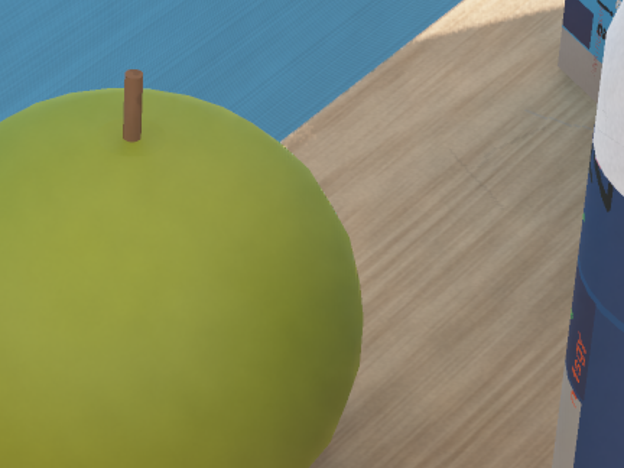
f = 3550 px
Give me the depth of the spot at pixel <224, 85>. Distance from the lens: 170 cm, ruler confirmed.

From what you told me, 170 cm.

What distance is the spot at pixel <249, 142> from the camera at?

The depth is 65 cm.

